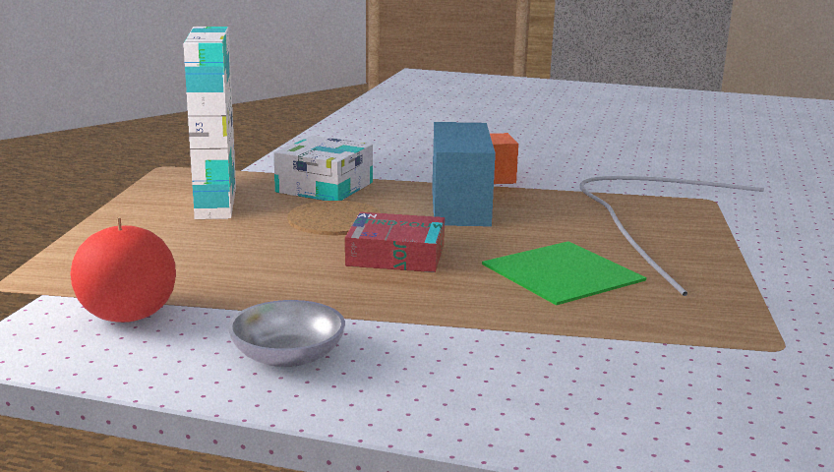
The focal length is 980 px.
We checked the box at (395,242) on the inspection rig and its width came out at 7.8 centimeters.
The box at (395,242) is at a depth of 77.7 centimeters.
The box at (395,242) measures 7.8 centimeters across.
